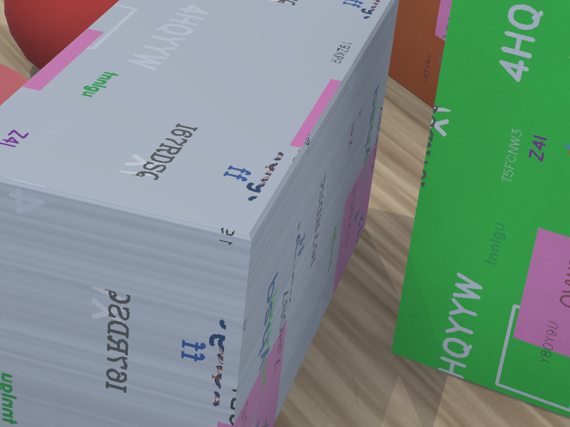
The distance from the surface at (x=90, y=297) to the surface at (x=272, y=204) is 4 centimeters.
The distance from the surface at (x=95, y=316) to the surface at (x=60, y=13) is 18 centimeters.
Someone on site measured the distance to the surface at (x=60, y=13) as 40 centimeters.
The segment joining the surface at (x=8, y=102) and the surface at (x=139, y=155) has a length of 3 centimeters.
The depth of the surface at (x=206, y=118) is 26 centimeters.
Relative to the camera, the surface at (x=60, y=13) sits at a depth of 40 centimeters.
